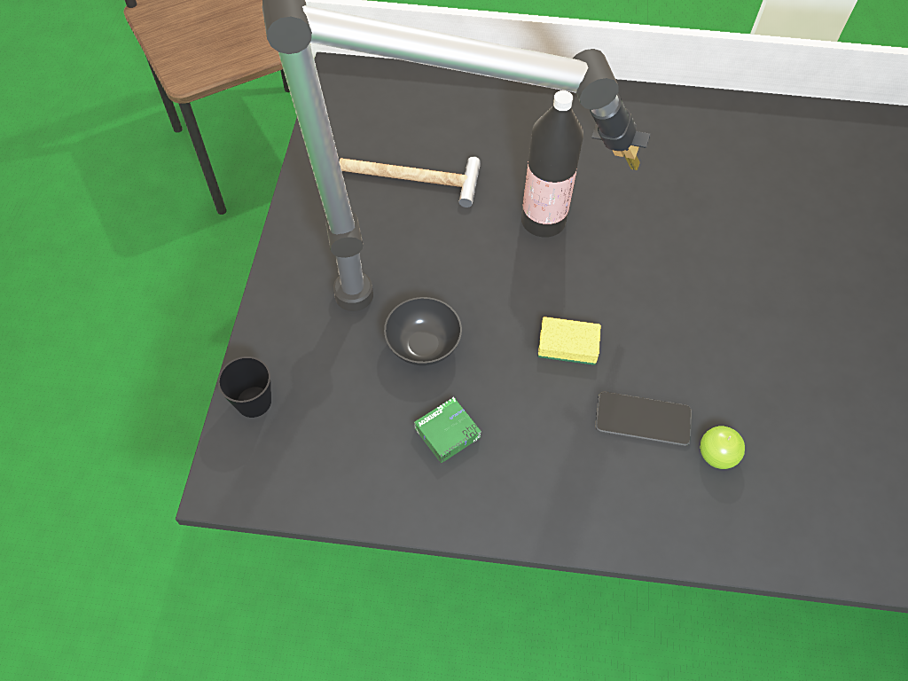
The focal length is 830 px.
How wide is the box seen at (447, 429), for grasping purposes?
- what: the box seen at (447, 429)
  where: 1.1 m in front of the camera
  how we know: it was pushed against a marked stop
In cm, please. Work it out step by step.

Distance = 110.0 cm (from the question)
Edges: (426, 443), (468, 415)
Span in the image = √((468 - 426)² + (443 - 415)²) = 50 px
Actual span = distance × span in the image / focal length = 110.0 × 50 / 830 = 6.6 cm
